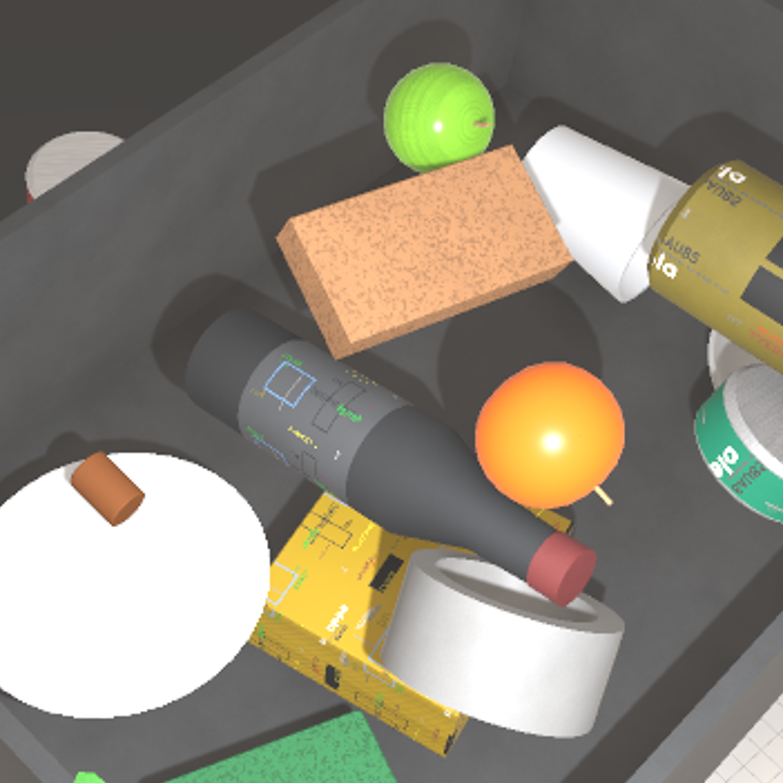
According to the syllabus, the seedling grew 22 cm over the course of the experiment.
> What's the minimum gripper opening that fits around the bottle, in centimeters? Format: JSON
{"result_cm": 5.8}
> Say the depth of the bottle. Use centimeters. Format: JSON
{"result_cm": 77.3}
